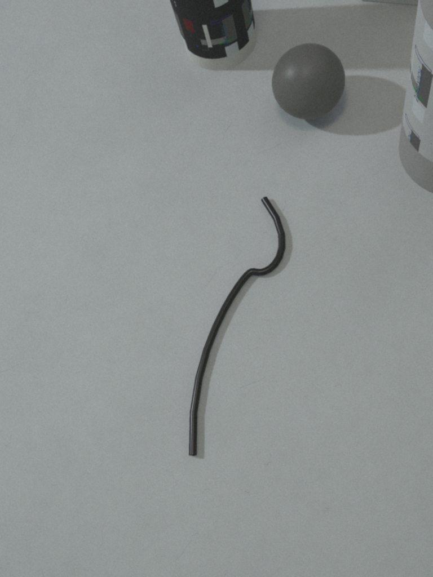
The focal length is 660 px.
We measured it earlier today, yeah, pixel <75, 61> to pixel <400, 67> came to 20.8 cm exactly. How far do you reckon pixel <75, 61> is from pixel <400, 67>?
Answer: 20.8 cm.
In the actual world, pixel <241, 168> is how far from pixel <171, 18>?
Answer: About 12.6 cm.
